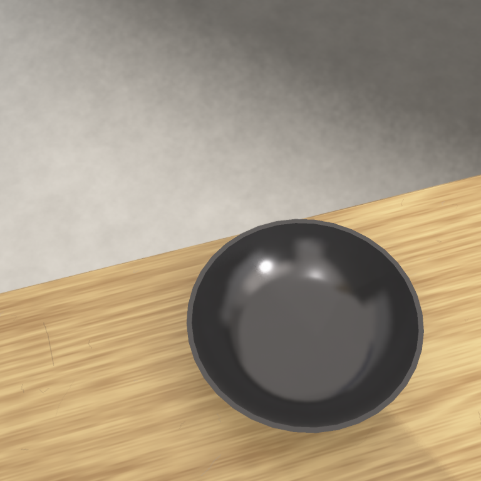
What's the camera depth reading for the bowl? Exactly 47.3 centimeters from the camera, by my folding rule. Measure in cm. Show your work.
Depth = 47.3 cm, as given
Answer: 47.3 cm
